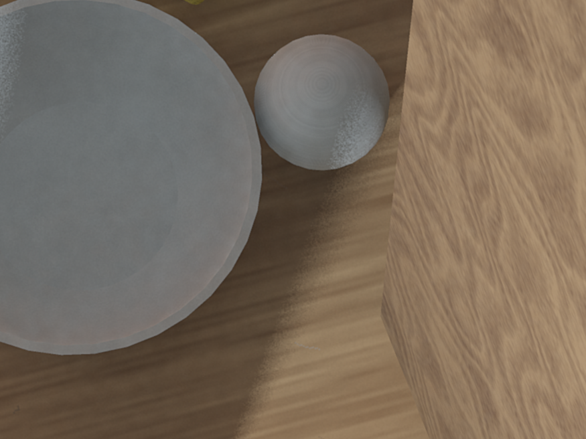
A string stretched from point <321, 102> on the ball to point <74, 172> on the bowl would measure 8.8 cm.
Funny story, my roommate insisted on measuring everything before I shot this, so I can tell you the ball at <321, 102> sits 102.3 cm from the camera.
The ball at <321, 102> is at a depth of 102.3 cm.
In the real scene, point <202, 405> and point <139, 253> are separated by 5.2 cm, point to point.
